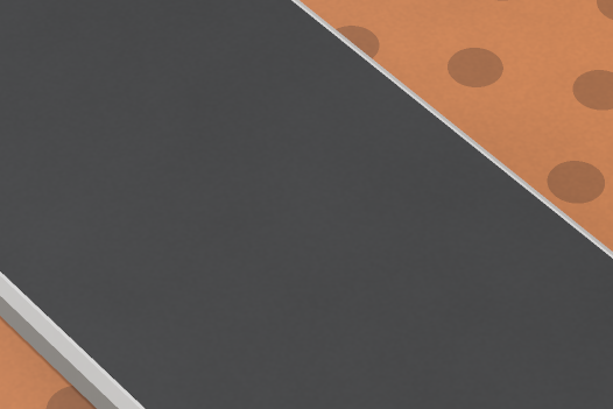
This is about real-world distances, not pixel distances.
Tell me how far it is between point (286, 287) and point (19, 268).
0.037 m

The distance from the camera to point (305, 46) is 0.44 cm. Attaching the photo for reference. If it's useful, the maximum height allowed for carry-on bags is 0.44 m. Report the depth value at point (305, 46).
It looks closer to 0.442 m, so I'd double-check that 0.44 cm.

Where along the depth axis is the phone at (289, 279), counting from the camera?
0.411 m

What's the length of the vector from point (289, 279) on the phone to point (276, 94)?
0.036 m

